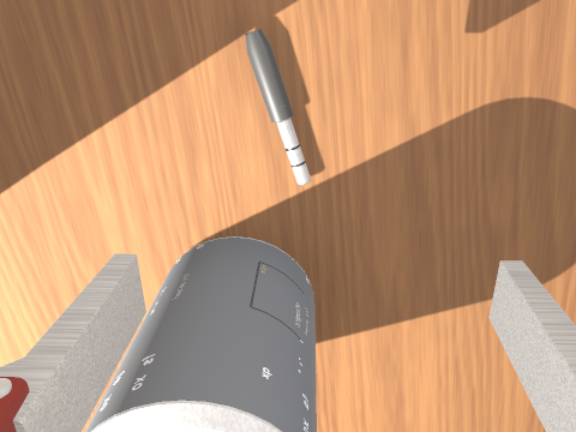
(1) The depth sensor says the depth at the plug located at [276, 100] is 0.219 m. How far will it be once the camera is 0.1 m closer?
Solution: 0.119 m
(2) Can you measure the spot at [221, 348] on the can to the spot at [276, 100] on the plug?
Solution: 0.11 m
